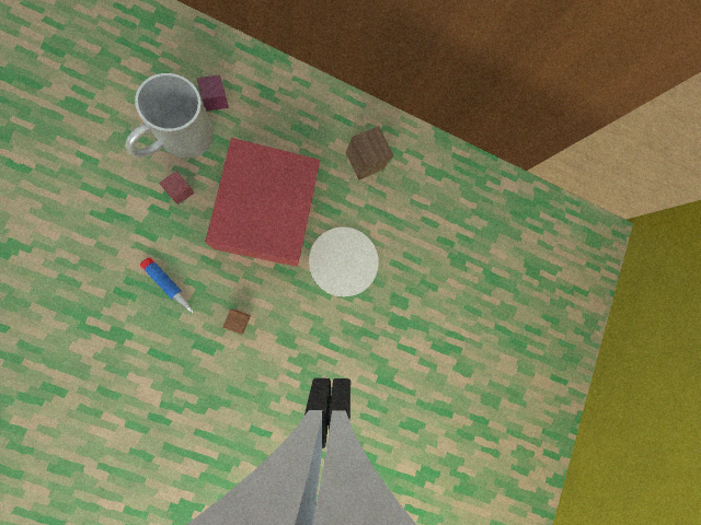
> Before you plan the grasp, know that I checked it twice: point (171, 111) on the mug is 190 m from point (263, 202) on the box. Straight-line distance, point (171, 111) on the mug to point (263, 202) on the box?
190 m can't be right. It looks like about 190 millimeters.
